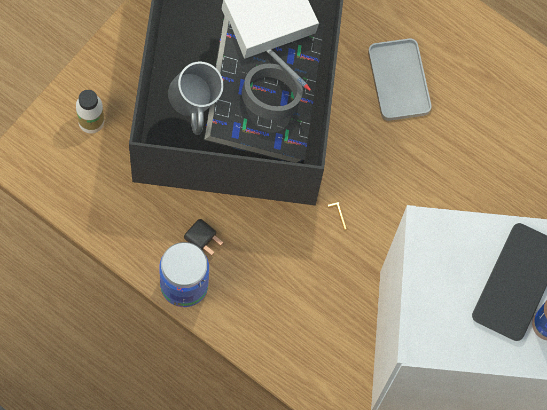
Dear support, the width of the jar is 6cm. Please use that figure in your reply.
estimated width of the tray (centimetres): 7
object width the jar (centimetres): 6
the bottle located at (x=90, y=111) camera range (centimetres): 205
